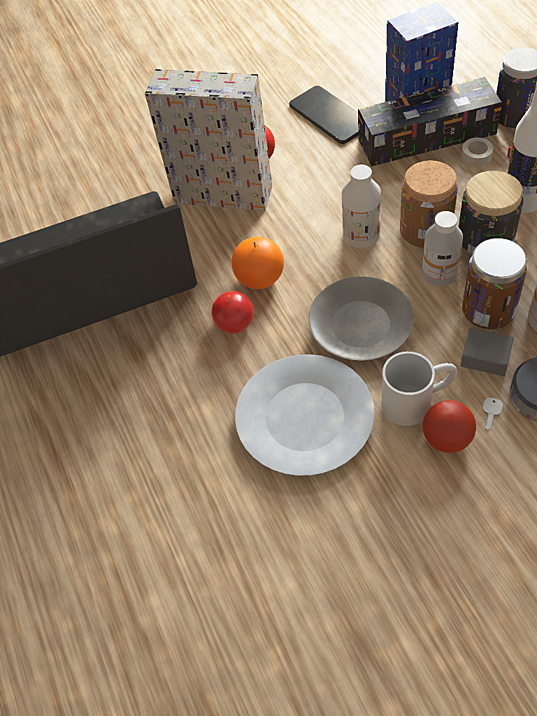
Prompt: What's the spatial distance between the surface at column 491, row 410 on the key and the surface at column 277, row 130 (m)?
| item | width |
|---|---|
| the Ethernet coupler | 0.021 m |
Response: About 0.649 m

